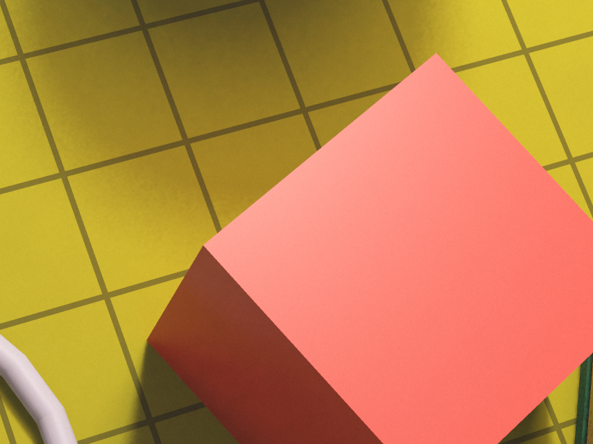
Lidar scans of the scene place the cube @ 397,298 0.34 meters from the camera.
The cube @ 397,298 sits 0.34 meters from the camera.
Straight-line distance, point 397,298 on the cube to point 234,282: 0.03 meters.
